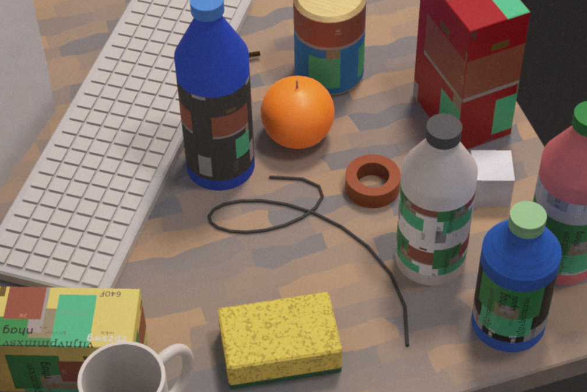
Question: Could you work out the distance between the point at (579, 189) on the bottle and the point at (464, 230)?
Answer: Around 11.4 cm

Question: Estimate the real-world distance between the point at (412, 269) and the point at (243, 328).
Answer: Around 17.2 cm

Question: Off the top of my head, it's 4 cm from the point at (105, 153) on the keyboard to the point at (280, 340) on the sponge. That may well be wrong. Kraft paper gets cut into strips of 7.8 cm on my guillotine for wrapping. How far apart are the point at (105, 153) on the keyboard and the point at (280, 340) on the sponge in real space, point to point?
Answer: Around 29.8 cm

